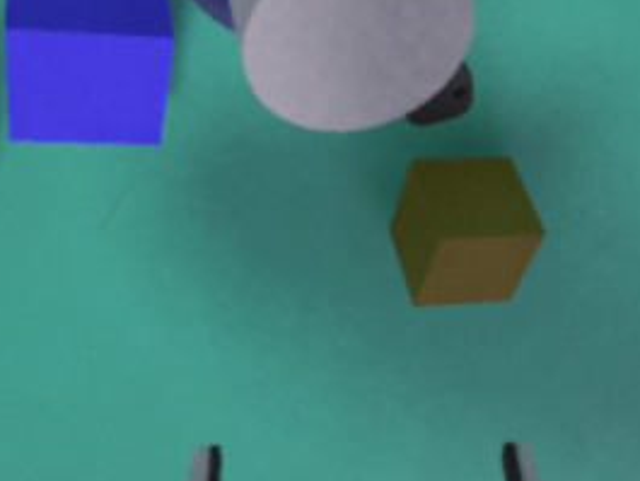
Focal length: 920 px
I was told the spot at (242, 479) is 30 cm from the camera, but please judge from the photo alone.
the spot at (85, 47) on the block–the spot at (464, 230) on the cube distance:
12 cm
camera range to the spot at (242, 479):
41 cm
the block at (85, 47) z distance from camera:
18 cm
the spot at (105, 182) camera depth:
25 cm
